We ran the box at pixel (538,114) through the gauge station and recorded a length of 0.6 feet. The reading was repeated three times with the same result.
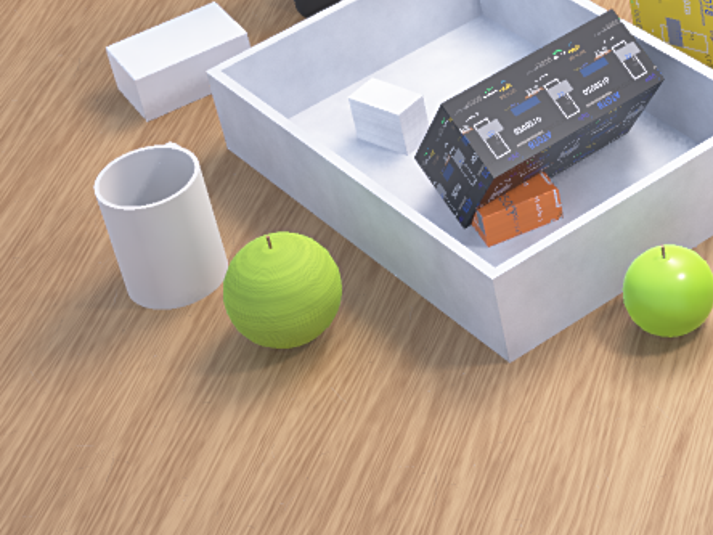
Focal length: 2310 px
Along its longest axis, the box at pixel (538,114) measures 0.6 feet.
